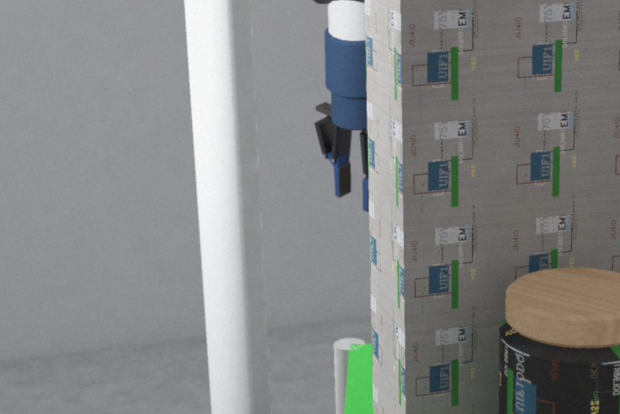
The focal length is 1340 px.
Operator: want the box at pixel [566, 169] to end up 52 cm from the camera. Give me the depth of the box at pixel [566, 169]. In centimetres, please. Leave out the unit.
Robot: 62.6
